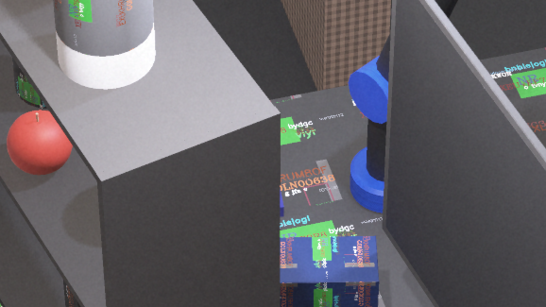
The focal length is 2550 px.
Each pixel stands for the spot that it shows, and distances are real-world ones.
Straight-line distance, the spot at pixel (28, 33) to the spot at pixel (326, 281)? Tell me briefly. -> Somewhere around 47 cm.
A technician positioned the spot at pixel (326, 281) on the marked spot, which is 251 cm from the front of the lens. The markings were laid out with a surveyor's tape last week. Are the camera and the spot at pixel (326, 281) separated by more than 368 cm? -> no
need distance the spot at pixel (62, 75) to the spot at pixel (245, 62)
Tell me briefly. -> Straight line: 177 cm.
